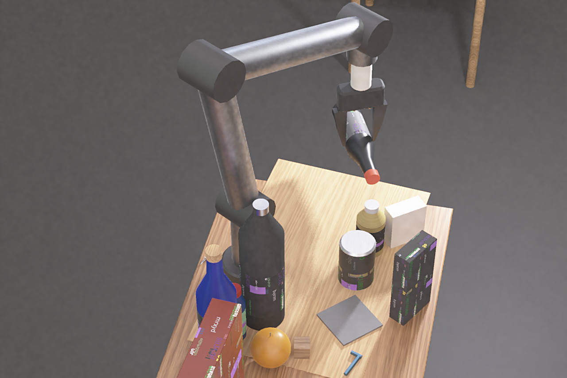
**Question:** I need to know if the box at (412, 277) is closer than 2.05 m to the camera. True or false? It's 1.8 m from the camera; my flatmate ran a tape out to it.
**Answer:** True.

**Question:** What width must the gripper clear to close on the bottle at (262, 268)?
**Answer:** 0.06 m

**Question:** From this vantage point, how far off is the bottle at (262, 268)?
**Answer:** 1.76 m from the camera.

